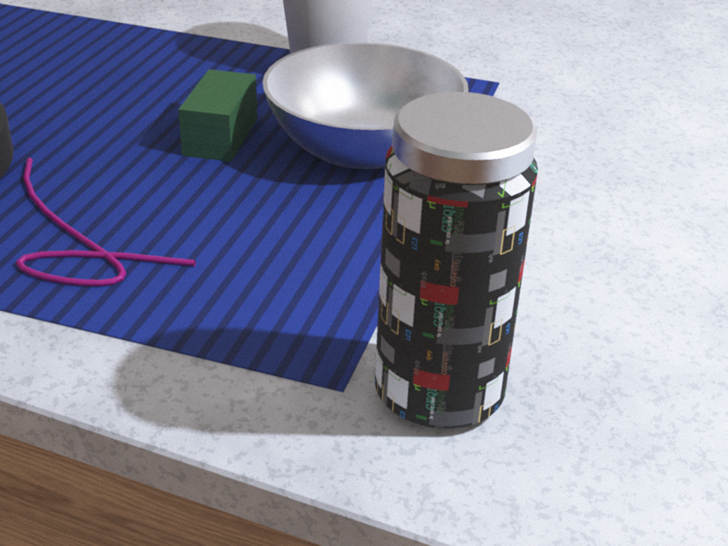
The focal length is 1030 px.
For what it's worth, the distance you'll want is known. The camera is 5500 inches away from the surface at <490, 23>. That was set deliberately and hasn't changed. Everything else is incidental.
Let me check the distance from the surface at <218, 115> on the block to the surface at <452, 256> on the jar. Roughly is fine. Around 12 inches
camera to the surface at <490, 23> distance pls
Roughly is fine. 5500 inches can't be right. It looks like about 37 inches.
